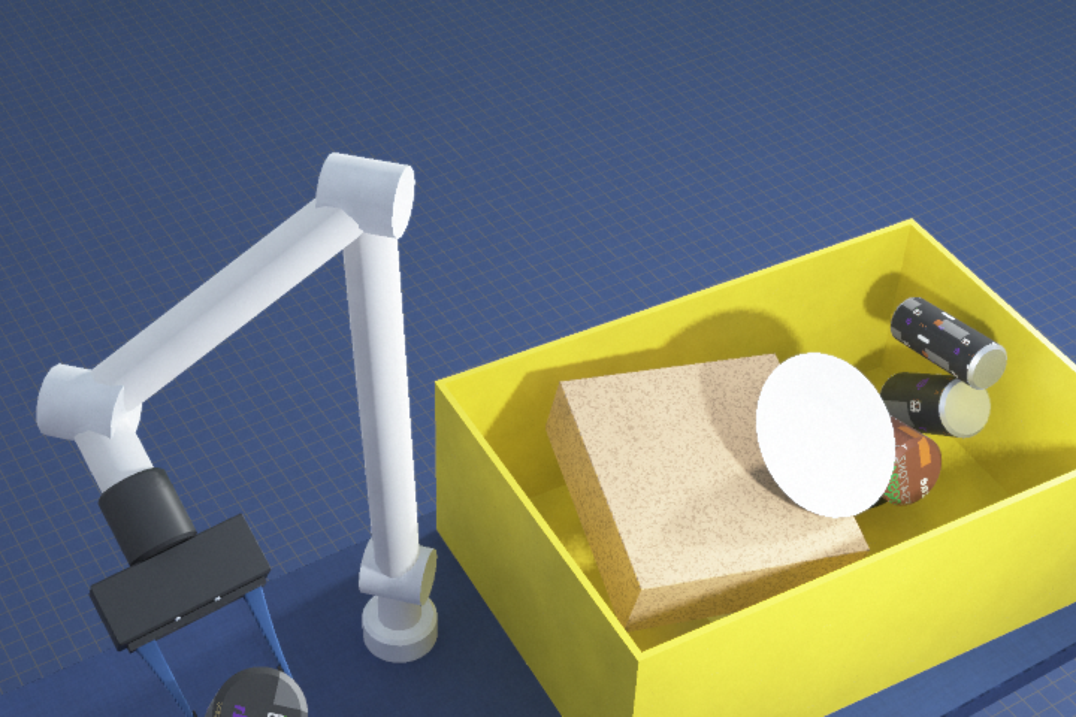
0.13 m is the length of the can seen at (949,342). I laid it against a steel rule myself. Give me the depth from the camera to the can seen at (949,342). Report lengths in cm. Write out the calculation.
Actual size = 13.0 cm (given)
Edges: (896, 312), (1000, 374)
Apparent size = √((1000 - 896)² + (374 - 312)²) = 121 px
Focal length ≈ 1810 px
Depth = focal length × actual size / apparent size = 1810 × 13.0 / 121 = 194.5 cm
